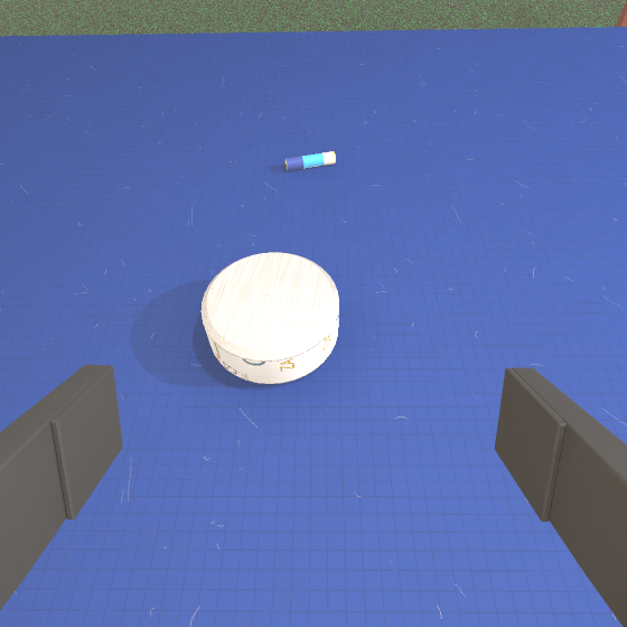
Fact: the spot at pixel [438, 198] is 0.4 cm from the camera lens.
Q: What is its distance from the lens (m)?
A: Roughly 0.4 m. The 0.4 cm figure must have the wrong number or unit.
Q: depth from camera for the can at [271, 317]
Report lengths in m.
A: 0.28 m
